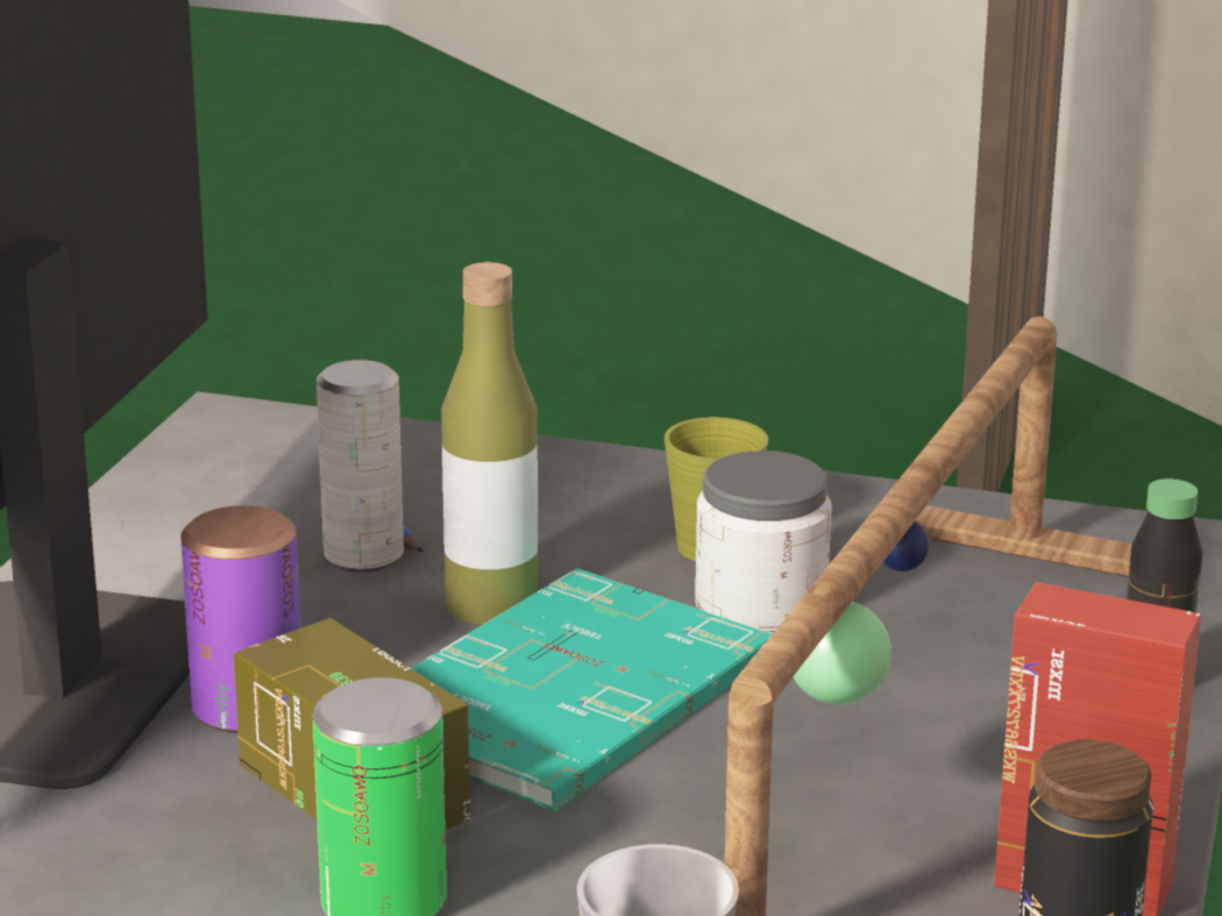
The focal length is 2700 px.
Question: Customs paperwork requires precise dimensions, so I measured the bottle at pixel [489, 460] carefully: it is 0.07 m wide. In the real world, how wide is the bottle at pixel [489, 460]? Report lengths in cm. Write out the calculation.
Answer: True size = 7.0 cm (as stated)
No estimate is needed, so the answer is 7.0 cm.
